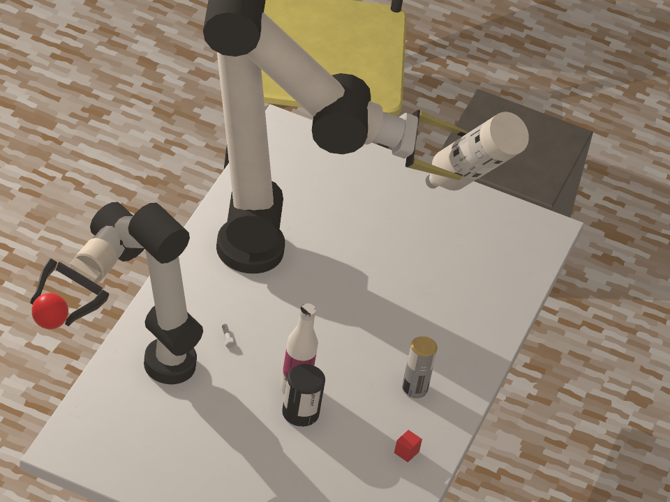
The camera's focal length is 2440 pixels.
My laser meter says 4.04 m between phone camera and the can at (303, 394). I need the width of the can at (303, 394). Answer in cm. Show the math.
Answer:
Distance = 404.0 cm (from the question)
Edges: (284, 392), (322, 398)
Apparent span = sqrt((322 - 284)^2 + (398 - 392)^2) = 38 px
Actual span = distance * apparent span / focal length = 404.0 * 38 / 2440 = 6.3 cm
